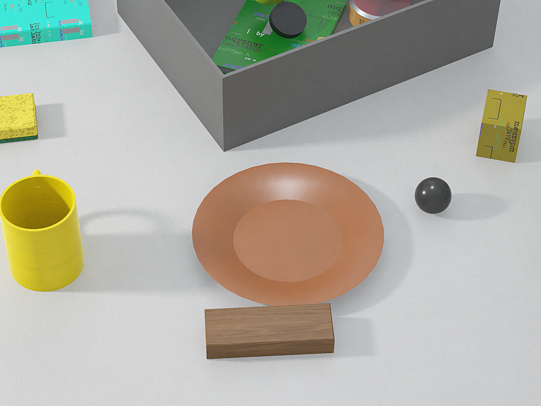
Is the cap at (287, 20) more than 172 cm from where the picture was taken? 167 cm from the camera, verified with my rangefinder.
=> no
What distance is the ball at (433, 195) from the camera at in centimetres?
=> about 147 cm
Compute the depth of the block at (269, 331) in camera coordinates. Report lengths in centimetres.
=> about 136 cm
